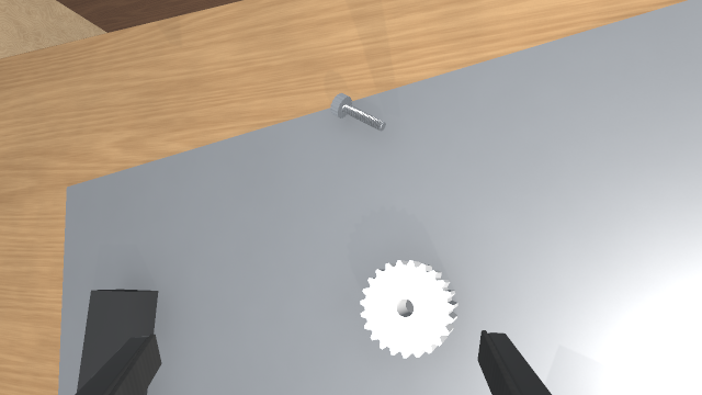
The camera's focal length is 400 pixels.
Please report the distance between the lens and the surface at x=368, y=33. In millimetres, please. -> The depth is 261 mm.
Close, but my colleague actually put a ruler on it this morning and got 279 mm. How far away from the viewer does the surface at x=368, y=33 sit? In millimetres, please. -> Depth: 279 mm.
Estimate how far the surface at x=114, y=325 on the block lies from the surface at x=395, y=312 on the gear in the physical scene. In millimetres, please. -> 197 mm
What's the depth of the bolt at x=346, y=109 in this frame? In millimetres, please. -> The depth is 259 mm.
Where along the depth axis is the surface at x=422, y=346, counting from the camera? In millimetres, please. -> The camera is 203 mm from the surface at x=422, y=346.
